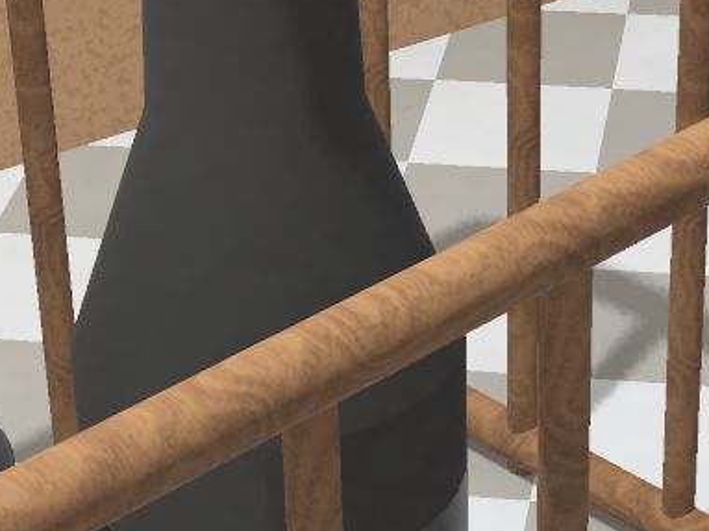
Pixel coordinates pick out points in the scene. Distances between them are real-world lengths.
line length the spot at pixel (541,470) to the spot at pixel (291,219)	5 cm
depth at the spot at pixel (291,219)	36.5 cm
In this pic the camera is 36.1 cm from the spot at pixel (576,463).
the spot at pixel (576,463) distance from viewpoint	36.1 cm
